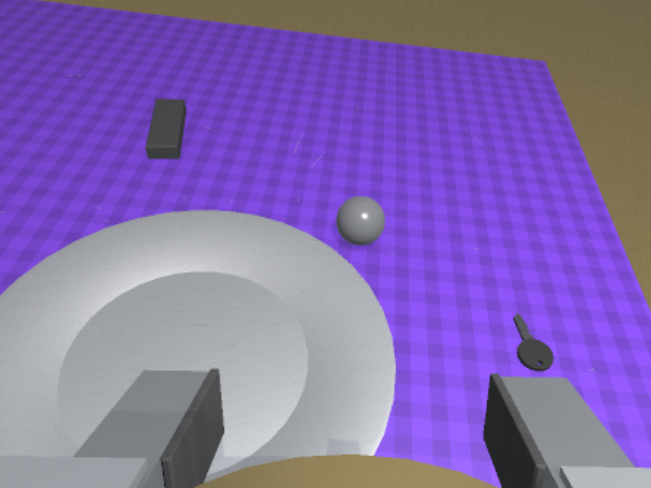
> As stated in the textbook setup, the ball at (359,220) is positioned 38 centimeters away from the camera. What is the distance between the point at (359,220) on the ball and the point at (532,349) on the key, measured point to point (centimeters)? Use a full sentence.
In the real scene, the point at (359,220) on the ball and the point at (532,349) on the key are separated by 15.7 centimeters, point to point.
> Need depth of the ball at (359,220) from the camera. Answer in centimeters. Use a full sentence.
In camera coordinates, the ball at (359,220) has a depth of 38 centimeters.
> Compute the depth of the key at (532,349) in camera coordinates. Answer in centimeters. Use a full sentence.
In camera coordinates, the key at (532,349) has a depth of 33.8 centimeters.
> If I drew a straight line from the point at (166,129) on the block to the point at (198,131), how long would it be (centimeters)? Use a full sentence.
As the crow flies, the point at (166,129) on the block to the point at (198,131) is 3.6 centimeters.
